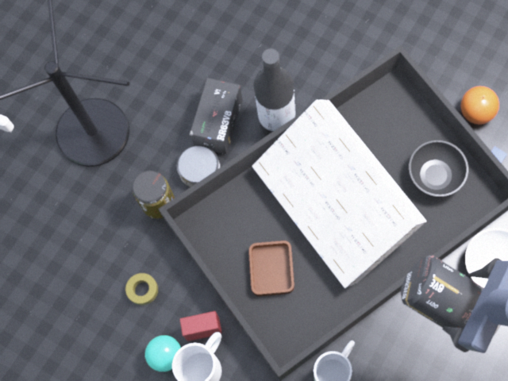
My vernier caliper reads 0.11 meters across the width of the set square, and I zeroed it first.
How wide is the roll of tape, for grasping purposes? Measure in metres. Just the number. 0.06
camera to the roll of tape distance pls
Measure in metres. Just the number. 1.71
